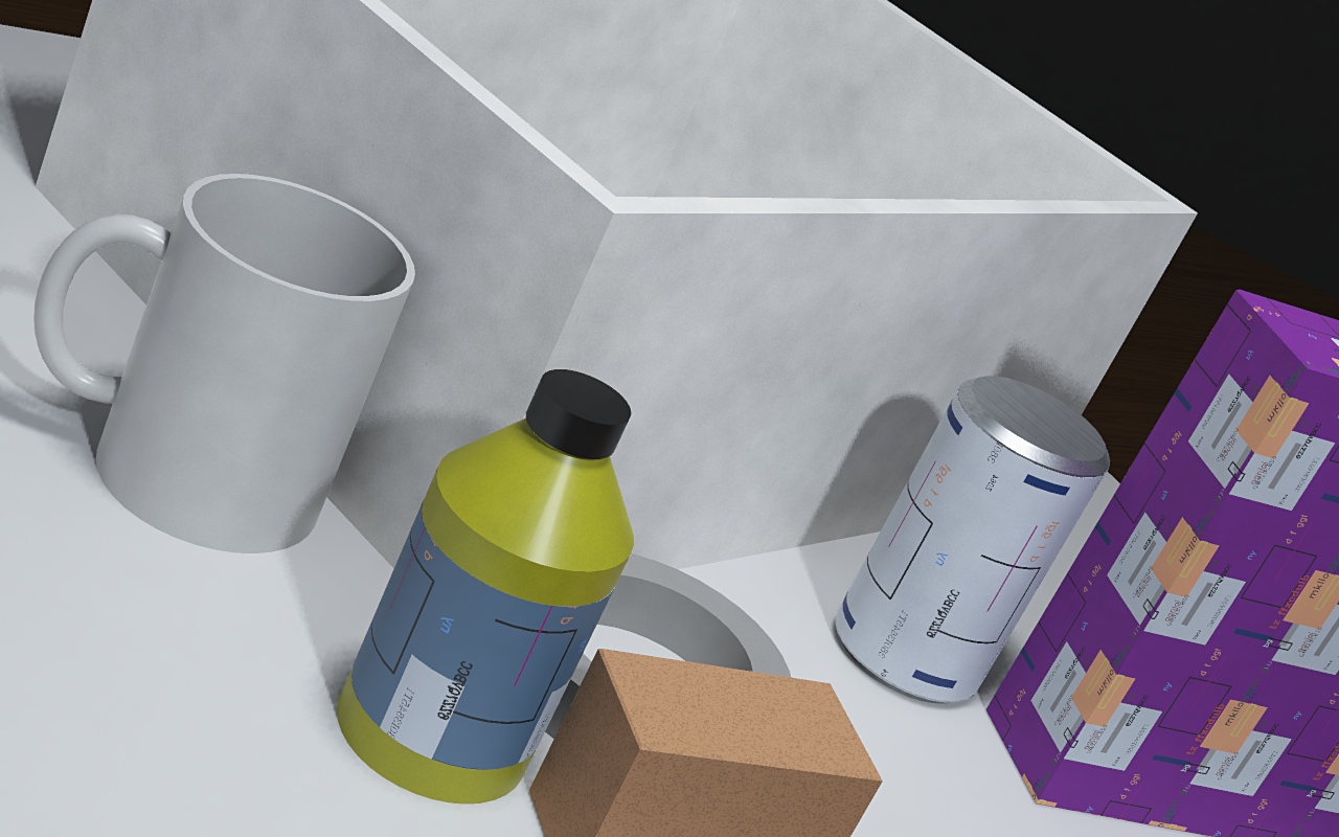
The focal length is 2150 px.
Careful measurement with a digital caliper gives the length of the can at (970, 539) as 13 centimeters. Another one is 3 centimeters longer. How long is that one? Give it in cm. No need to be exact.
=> 16 centimeters
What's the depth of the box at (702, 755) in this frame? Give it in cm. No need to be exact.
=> 64 centimeters
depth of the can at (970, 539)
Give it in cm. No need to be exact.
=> 81 centimeters
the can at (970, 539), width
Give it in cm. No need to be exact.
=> 6 centimeters
